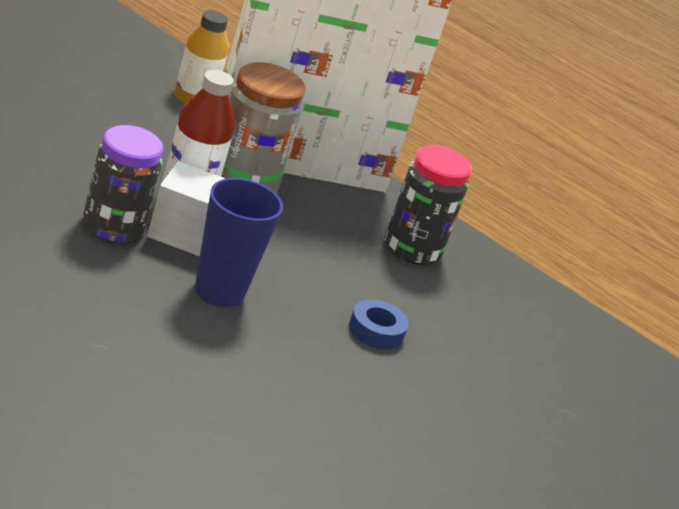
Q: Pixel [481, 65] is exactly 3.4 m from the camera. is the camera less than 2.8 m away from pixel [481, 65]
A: No
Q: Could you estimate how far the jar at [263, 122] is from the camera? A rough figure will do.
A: 1.4 m
